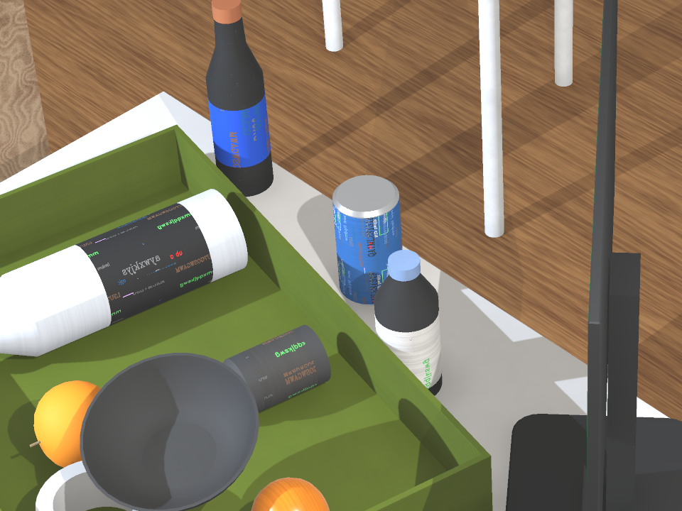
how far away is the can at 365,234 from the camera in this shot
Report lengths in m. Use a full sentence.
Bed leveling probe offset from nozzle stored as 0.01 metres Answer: Seen from the camera, the can at 365,234 lies at a depth of 2.32 metres.
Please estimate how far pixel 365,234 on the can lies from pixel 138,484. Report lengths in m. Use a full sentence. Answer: From pixel 365,234 on the can to pixel 138,484 it is 0.36 metres.
